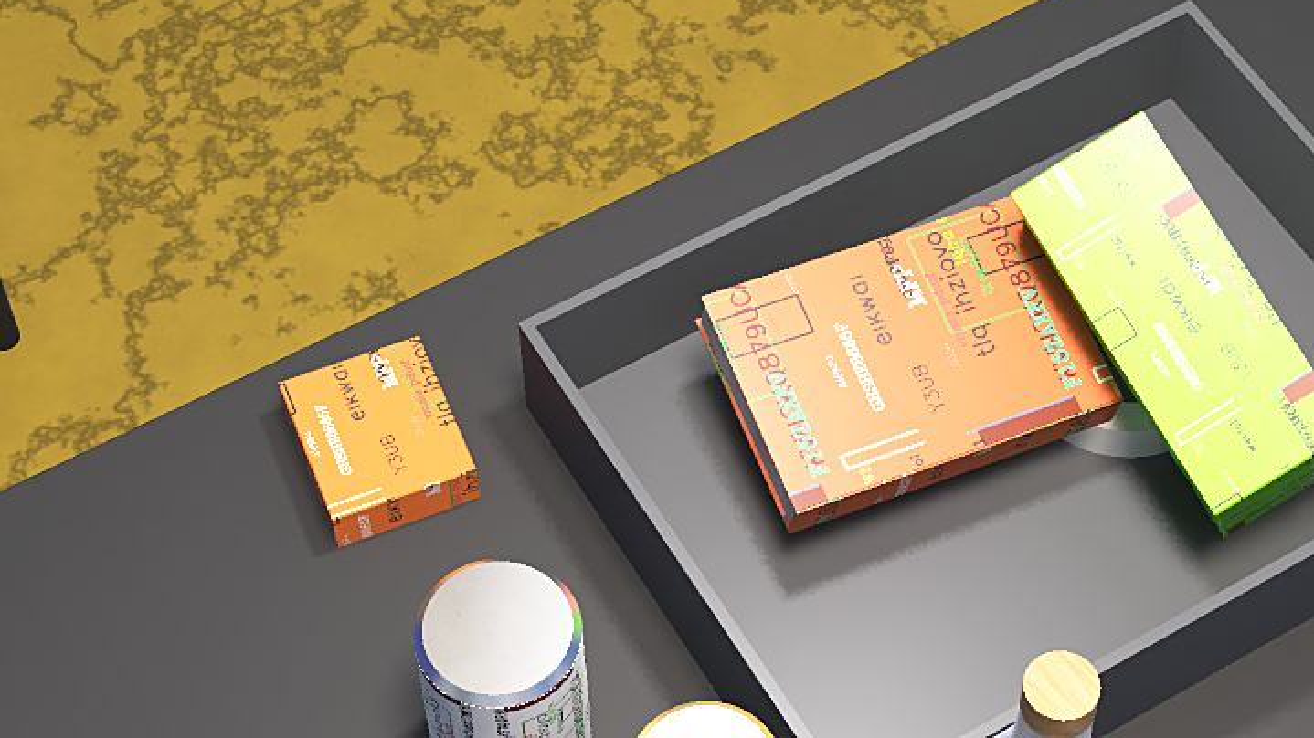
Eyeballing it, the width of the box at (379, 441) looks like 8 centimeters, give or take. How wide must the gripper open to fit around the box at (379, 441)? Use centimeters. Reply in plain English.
7 centimeters
